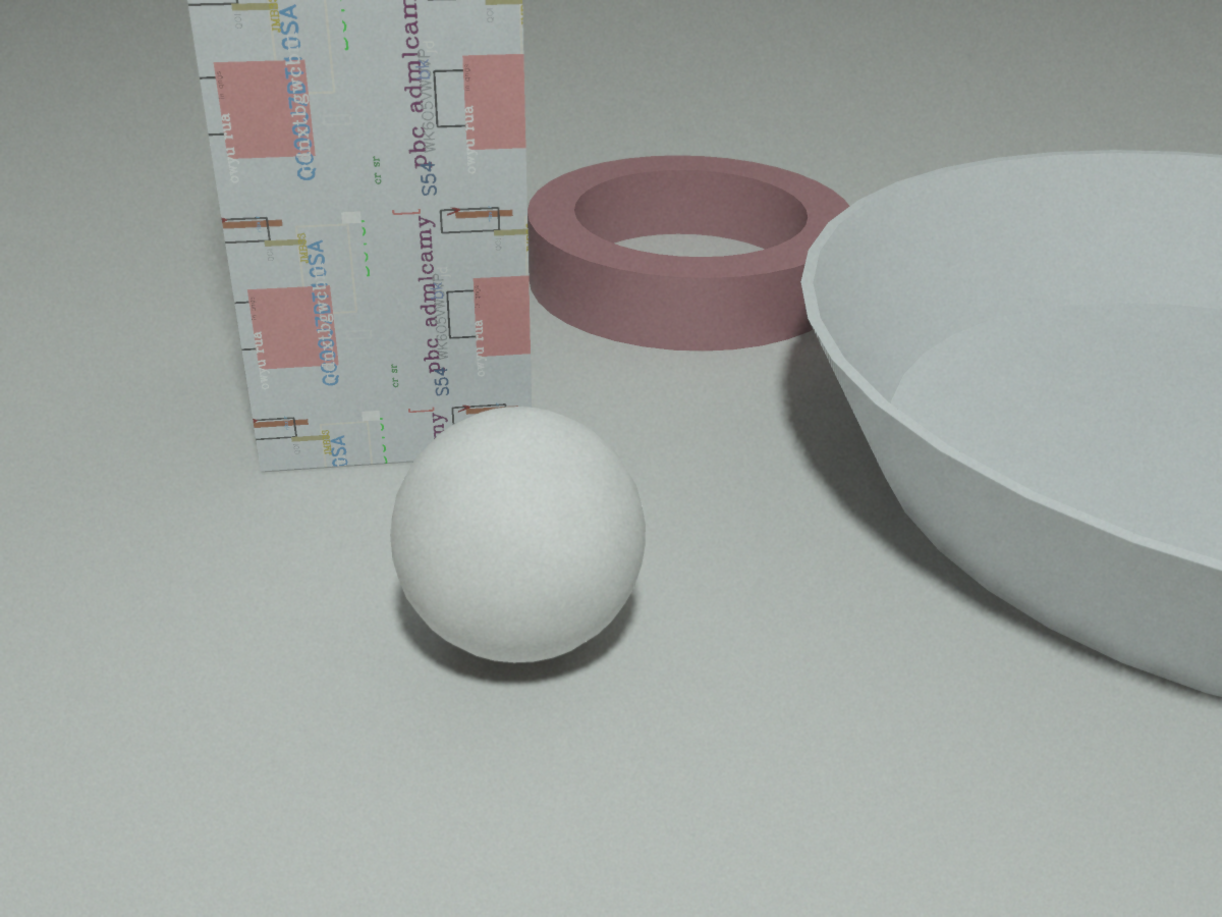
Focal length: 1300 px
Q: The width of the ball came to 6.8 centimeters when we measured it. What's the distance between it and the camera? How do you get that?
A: True size = 6.8 cm (given)
Opposite edges: (406, 478), (631, 591)
Apparent size = √((631 - 406)² + (591 - 478)²) = 252 px
Depth = focal length · true size / apparent size = 1300 · 6.8 / 252 = 35.1 cm
